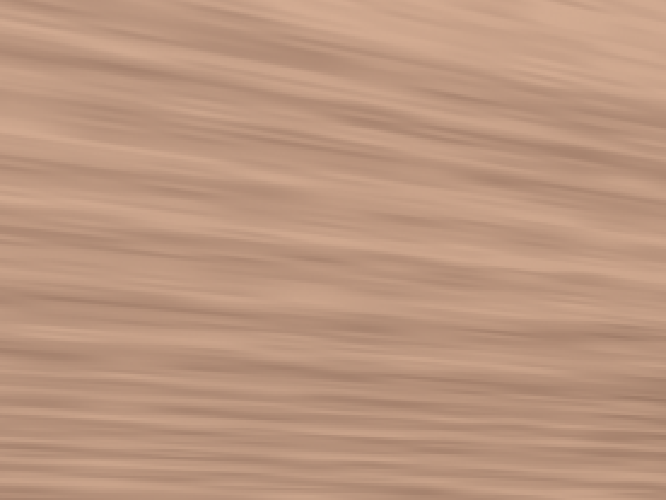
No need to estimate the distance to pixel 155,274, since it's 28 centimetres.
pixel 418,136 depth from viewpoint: 29 centimetres
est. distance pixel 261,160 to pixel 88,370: 7 centimetres
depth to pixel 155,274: 28 centimetres
